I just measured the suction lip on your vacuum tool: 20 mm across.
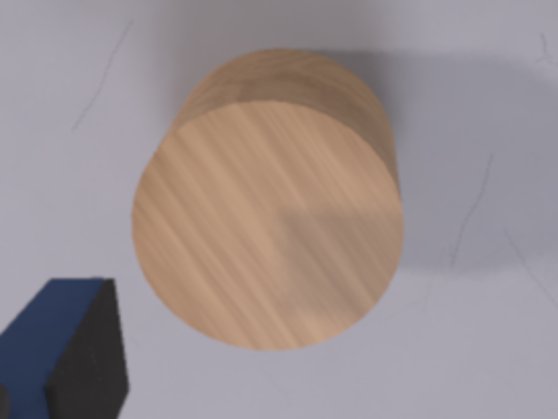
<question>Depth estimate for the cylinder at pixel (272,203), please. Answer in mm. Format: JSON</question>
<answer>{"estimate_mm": 140}</answer>
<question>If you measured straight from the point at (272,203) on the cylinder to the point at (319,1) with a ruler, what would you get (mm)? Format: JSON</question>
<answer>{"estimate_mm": 40}</answer>
